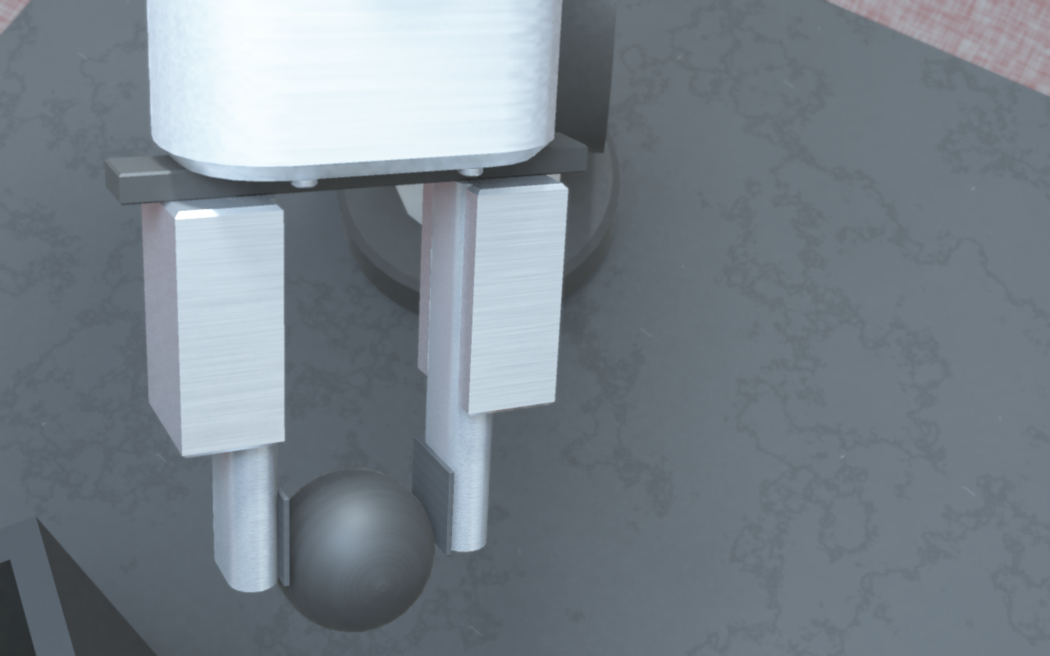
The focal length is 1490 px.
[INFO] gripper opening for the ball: 3.2cm.
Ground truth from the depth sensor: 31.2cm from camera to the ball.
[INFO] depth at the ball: 31.2cm.
